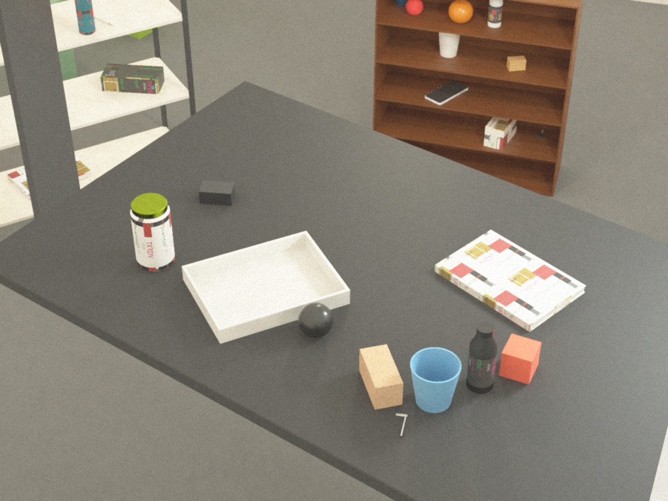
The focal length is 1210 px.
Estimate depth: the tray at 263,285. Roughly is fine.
2.4 m
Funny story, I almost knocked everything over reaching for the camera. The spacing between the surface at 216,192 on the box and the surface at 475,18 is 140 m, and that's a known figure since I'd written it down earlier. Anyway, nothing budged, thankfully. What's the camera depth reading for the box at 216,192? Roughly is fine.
2.6 m
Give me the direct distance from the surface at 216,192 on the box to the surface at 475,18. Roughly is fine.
Roughly 1.7 m. The 140 m figure must have the wrong number or unit.
